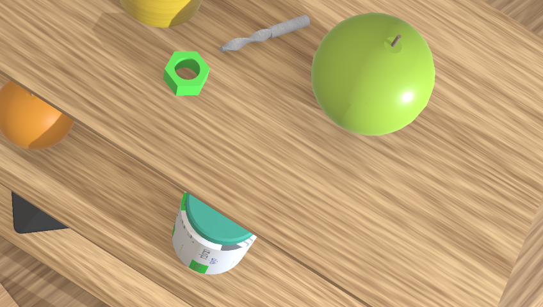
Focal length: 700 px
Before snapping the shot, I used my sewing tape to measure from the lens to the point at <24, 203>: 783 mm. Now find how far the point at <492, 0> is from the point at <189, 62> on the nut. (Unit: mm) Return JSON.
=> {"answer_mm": 797}
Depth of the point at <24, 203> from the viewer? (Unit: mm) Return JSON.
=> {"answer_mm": 783}
